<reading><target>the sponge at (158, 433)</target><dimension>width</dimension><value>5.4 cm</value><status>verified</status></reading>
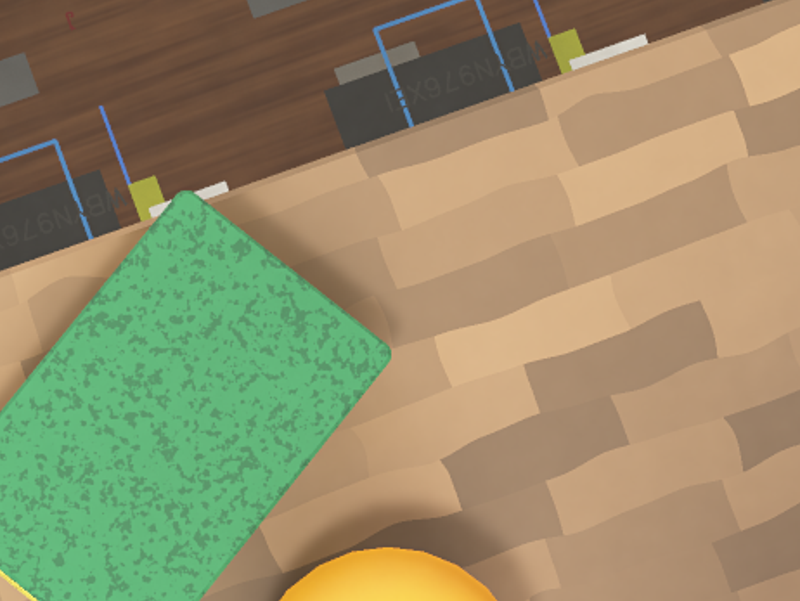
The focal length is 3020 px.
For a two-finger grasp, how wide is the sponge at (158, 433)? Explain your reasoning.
True span ~ 5.4 cm (from the question)
No estimate is needed, so the answer is 5.4 cm.
